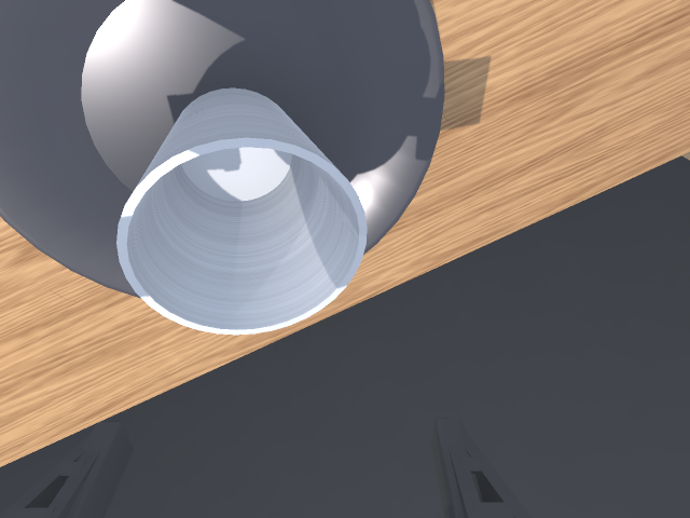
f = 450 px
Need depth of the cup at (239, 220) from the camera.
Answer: 8.9 inches.
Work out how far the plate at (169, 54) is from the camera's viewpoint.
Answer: 7.4 inches.
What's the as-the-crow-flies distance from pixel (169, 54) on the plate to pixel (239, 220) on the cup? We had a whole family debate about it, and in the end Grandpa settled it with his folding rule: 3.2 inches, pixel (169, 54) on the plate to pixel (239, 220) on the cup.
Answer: 3.2 inches.
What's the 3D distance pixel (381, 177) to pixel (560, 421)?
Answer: 18.7 inches.
